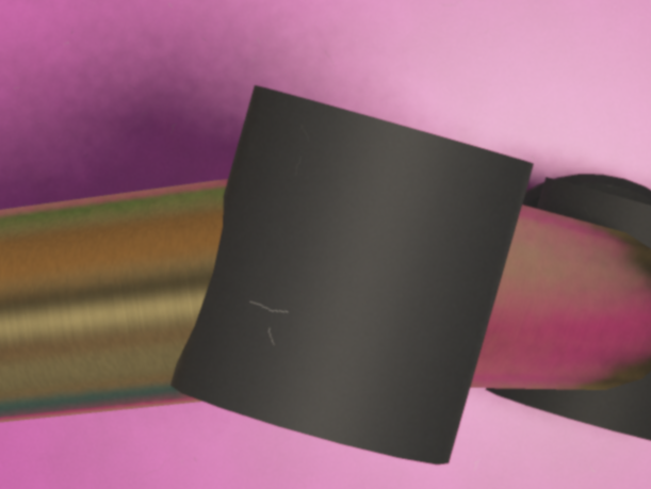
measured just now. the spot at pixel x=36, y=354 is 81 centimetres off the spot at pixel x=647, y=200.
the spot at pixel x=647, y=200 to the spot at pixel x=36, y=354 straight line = 81 centimetres
